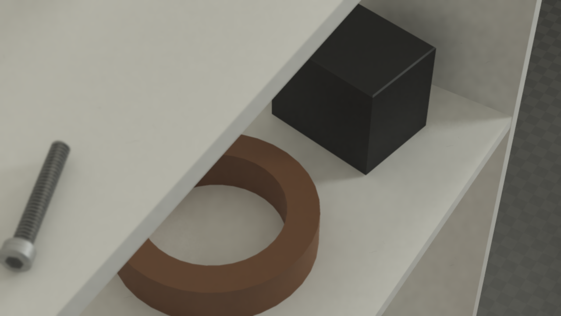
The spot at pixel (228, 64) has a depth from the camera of 39.3 centimeters.
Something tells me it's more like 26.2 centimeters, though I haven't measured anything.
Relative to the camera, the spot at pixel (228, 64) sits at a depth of 39.3 centimeters.
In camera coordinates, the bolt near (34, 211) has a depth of 33.9 centimeters.
